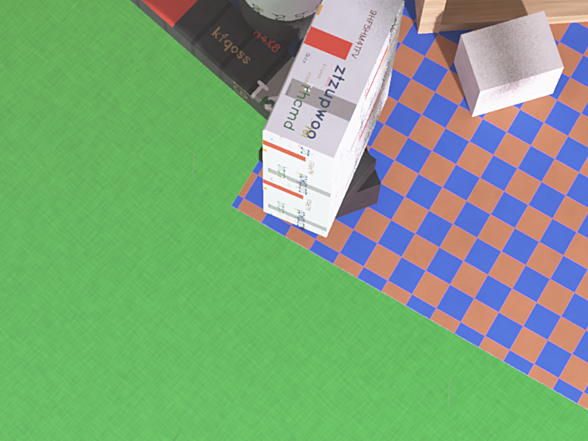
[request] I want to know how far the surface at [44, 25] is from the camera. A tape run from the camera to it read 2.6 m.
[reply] 2.6 m.
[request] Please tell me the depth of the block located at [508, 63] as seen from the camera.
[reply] 1.598 m.
